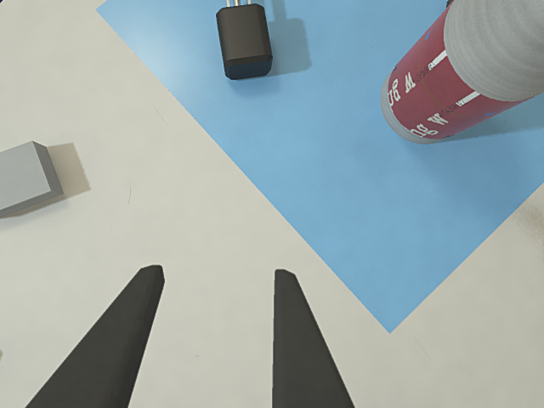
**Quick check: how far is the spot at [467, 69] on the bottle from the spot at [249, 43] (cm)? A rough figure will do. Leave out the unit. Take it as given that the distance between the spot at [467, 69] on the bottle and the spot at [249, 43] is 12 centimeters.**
12

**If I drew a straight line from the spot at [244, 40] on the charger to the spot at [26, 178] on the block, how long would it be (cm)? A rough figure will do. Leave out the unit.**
15

